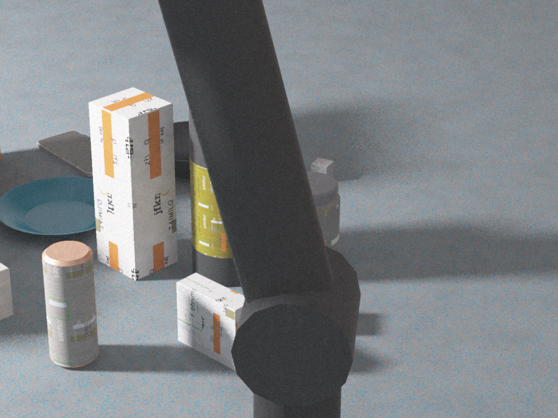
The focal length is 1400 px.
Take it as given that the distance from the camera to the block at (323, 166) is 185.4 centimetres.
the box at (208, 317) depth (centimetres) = 145.9
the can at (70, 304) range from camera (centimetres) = 142.2
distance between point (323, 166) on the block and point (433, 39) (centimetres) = 59.3
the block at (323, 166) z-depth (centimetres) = 185.4
